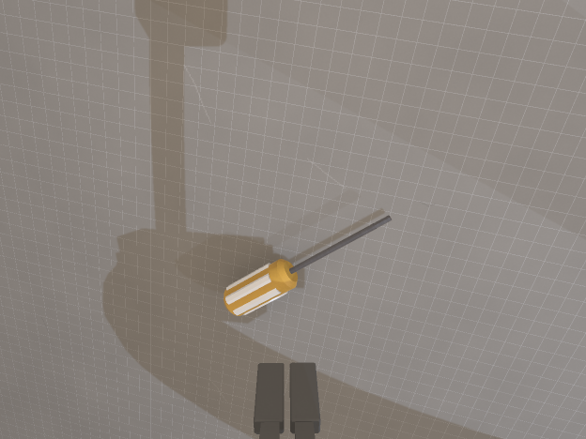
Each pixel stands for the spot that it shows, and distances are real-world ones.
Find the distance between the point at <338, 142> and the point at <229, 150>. 64 millimetres.
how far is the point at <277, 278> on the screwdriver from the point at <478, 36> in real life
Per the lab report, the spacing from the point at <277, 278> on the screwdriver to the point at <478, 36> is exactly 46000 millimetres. It looks closer to 164 millimetres, so I'd double-check that 46000 millimetres.
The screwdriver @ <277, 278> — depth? 240 millimetres.
